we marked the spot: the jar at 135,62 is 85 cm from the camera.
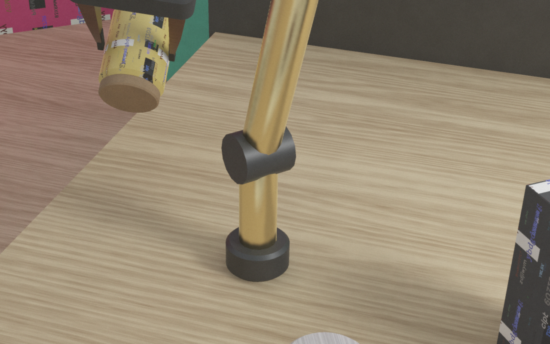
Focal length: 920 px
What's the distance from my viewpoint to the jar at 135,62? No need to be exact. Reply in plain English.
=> The stated value is 85 cm.
